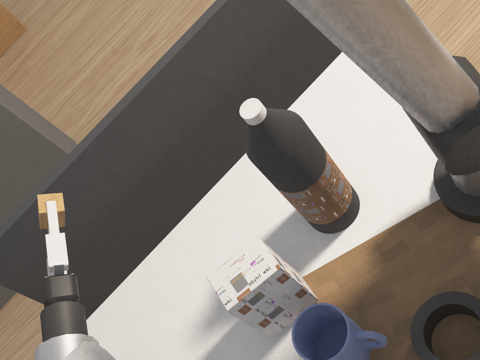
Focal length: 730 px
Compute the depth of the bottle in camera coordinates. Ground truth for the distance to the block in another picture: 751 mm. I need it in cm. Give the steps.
True span: about 8.5 cm
Endpoints: (271, 182), (321, 145)
Apparent span = sqrt((321 - 271)^2 + (182 - 145)^2) = 62 px
Distance = focal length * true span / apparent span = 730 * 8.5 / 62 = 100.1 cm
